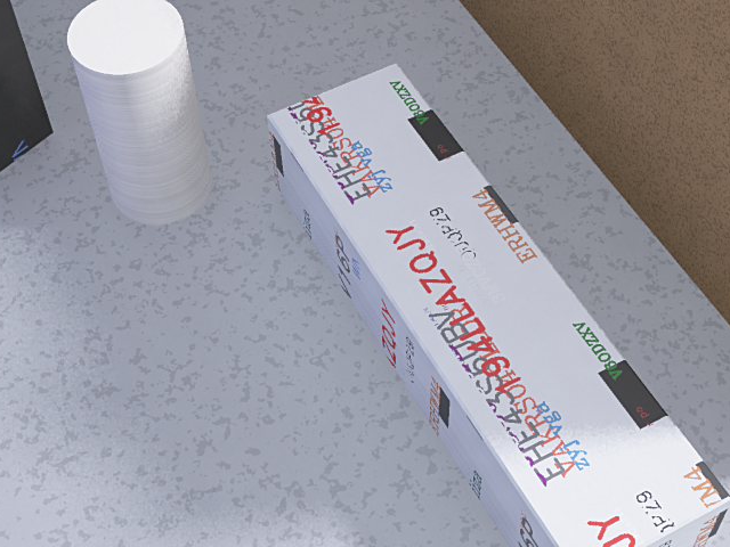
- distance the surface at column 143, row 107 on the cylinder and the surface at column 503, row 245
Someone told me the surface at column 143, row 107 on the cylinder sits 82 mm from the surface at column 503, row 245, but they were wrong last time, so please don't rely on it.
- 114 mm
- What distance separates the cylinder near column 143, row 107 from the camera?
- 389 mm
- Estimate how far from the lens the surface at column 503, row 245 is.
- 381 mm
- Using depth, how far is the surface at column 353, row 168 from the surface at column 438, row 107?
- 74 mm
